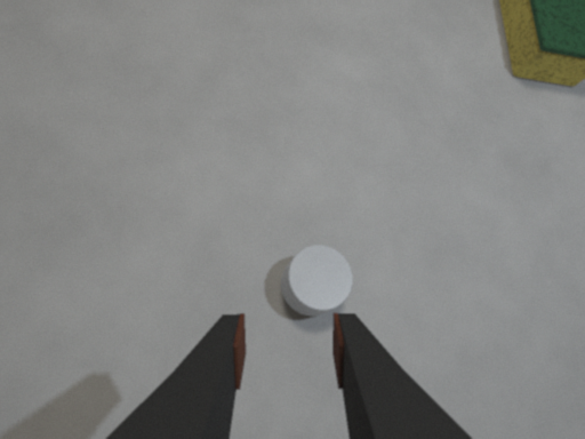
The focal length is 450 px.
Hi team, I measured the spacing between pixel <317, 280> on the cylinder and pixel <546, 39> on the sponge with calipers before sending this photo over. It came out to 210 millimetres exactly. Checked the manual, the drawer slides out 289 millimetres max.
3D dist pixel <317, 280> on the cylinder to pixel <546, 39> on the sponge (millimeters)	210
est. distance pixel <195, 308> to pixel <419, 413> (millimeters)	144
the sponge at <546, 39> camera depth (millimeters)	272
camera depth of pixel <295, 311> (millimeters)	214
